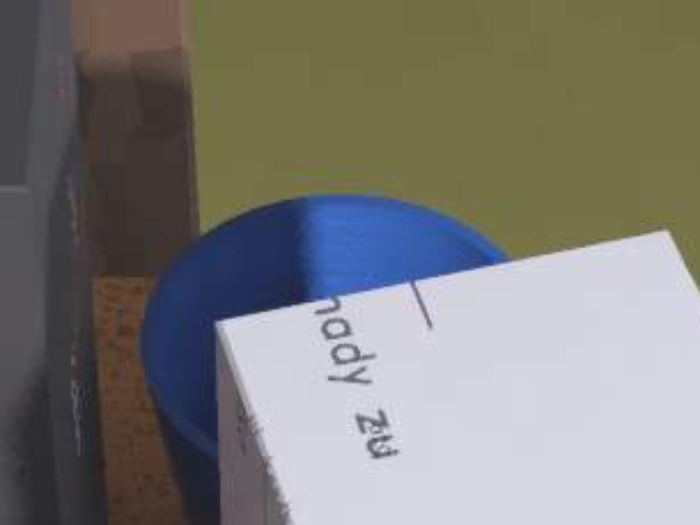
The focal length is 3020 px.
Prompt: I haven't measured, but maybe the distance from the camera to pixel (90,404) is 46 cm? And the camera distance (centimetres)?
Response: 59.8

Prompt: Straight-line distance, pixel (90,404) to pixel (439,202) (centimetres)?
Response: 113.8

